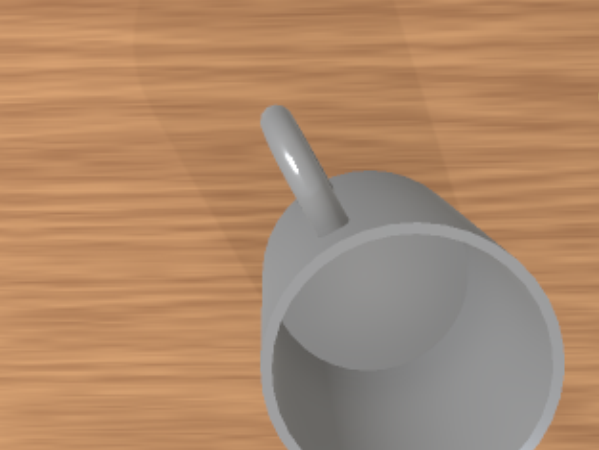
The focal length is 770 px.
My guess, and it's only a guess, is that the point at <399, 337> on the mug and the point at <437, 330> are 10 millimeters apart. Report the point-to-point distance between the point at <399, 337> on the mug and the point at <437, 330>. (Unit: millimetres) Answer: 15
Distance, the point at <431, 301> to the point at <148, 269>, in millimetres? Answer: 108
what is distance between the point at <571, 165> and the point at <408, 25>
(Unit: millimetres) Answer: 79
